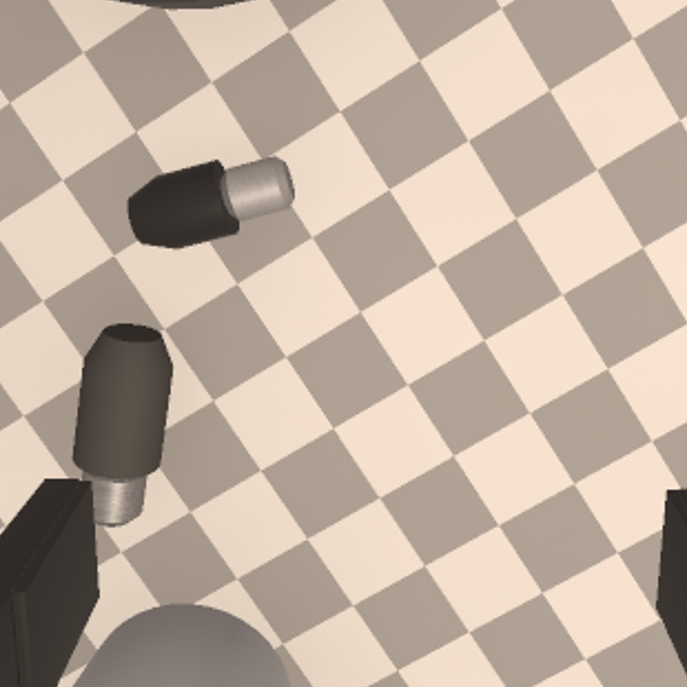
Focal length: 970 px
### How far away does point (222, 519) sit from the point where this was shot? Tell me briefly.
Point (222, 519) has a depth from the camera of 23.6 cm.

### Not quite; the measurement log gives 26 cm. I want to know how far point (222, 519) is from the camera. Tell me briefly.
The camera is separated from point (222, 519) by 26 cm.

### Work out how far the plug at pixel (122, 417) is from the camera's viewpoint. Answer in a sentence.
The camera is separated from the plug at pixel (122, 417) by 23 cm.

